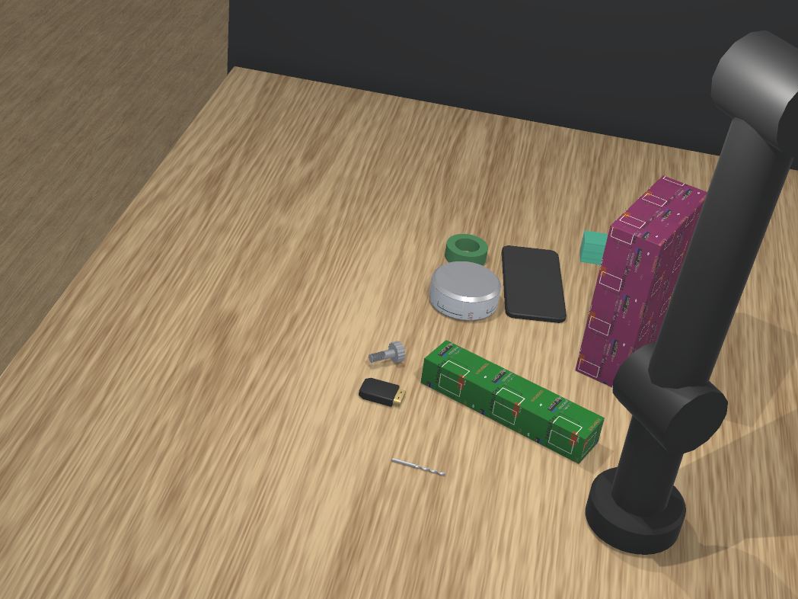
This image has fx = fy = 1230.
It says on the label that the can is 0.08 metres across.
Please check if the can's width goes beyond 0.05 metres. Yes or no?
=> yes
